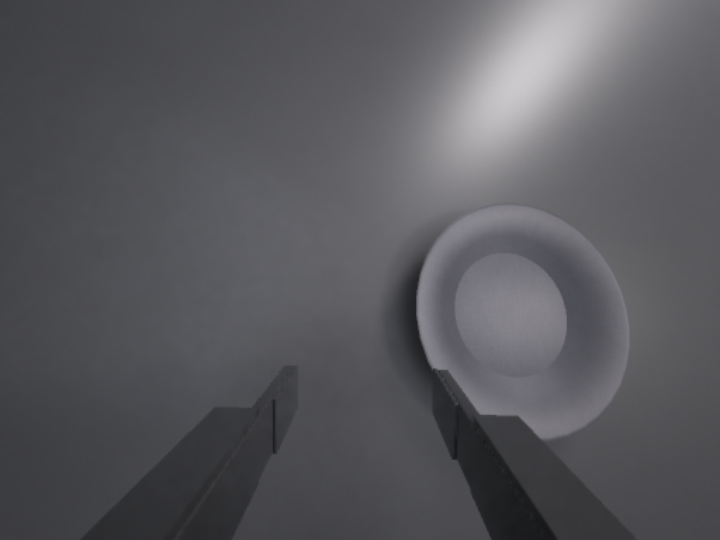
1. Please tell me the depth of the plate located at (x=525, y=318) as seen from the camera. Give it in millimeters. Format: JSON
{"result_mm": 231}
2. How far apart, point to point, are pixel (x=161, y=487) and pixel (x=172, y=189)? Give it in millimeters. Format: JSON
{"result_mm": 222}
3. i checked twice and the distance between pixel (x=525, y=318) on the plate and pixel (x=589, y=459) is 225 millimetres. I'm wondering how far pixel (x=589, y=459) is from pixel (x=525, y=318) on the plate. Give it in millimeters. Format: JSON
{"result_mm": 225}
